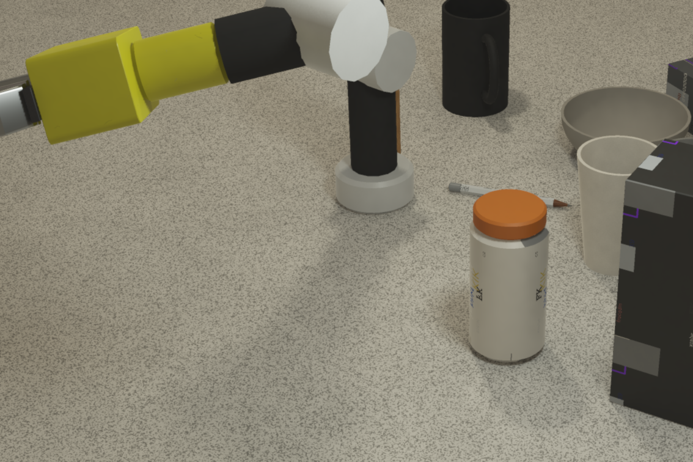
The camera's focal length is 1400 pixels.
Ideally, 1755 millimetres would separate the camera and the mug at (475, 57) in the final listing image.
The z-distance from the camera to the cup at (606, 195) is 1195 millimetres.
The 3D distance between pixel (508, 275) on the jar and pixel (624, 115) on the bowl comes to 441 millimetres.
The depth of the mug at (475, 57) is 1485 millimetres.
